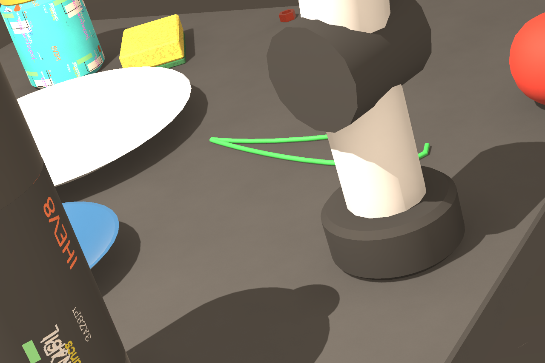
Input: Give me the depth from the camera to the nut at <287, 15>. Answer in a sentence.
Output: The camera is 105.1 centimetres from the nut at <287, 15>.
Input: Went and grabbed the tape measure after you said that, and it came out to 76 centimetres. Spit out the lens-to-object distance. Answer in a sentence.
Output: That's 76 centimetres.
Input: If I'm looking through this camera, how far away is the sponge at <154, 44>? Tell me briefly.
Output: 73.8 centimetres.
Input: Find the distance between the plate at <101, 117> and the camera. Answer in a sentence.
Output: The camera is 67.9 centimetres from the plate at <101, 117>.
